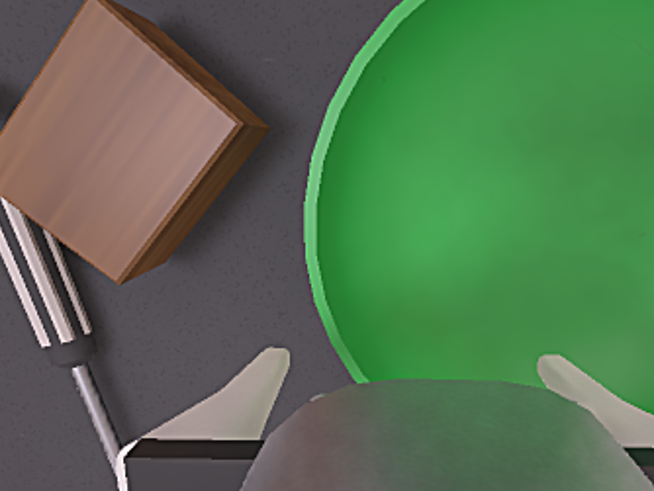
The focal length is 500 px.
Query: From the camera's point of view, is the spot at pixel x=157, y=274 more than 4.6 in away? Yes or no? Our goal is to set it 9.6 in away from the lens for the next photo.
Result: yes
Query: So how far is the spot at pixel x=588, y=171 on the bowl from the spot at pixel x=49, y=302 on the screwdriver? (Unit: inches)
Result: 6.9 in
